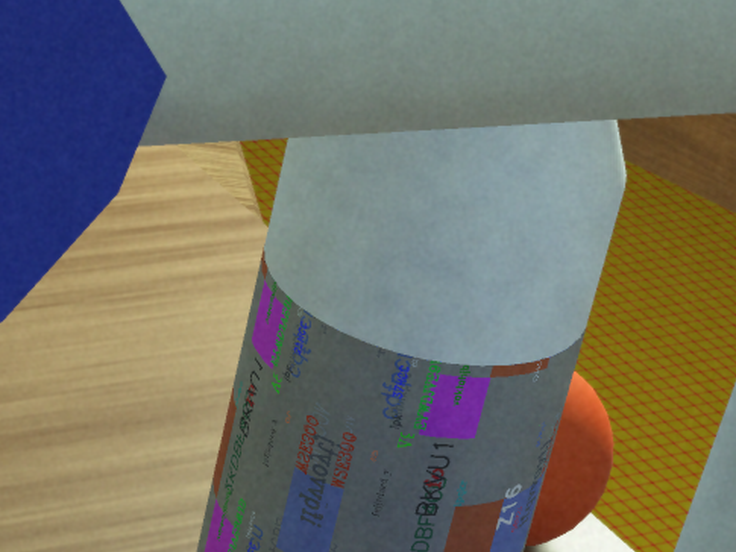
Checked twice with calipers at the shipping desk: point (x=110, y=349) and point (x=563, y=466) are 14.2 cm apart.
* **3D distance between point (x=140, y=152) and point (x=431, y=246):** 37.9 cm
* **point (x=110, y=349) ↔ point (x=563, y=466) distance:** 14.2 cm
